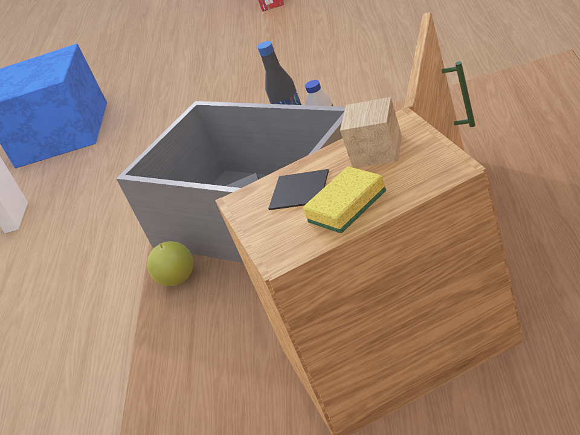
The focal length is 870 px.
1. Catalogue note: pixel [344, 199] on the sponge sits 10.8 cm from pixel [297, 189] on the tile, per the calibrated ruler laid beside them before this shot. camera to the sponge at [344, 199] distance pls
The camera sees the sponge at [344, 199] at a depth of 105.8 cm.
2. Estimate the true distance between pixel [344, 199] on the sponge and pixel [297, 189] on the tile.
The distance from pixel [344, 199] on the sponge to pixel [297, 189] on the tile is 10.8 cm.
